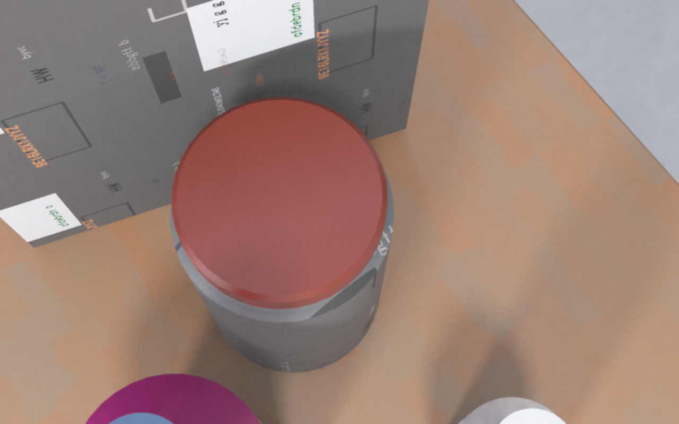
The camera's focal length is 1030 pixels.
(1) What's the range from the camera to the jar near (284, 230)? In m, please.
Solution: 0.347 m
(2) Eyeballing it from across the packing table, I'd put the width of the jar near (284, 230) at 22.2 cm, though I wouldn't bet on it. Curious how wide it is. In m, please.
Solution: 0.078 m
